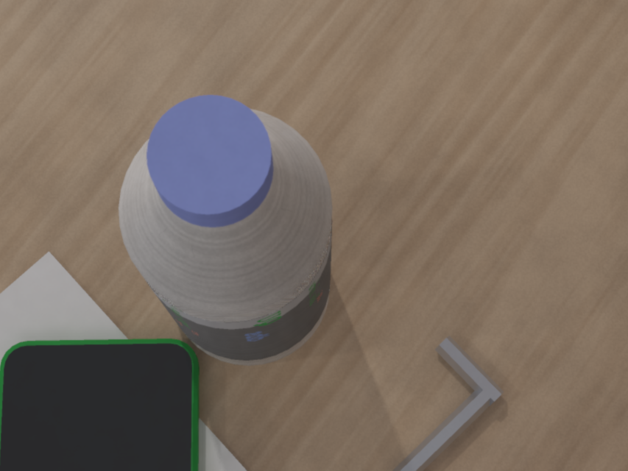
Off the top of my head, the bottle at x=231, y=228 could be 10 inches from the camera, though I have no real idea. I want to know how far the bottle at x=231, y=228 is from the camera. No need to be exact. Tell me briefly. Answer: 12 inches from the camera.
